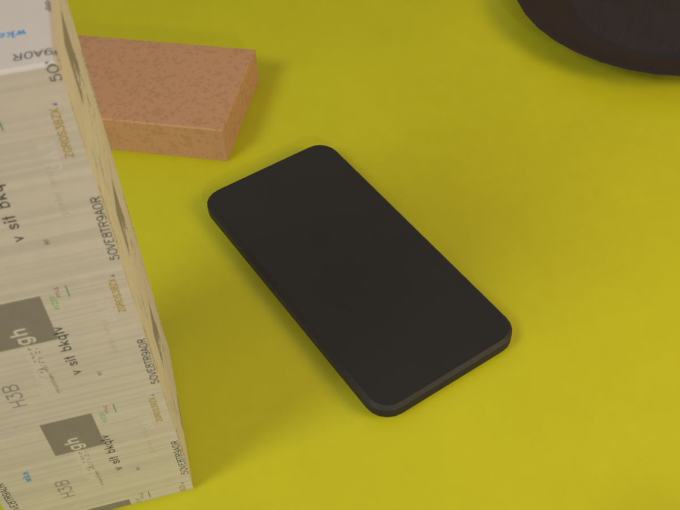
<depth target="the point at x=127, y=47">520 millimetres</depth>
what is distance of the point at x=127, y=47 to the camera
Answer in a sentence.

The range from the camera to the point at x=127, y=47 is 520 millimetres.

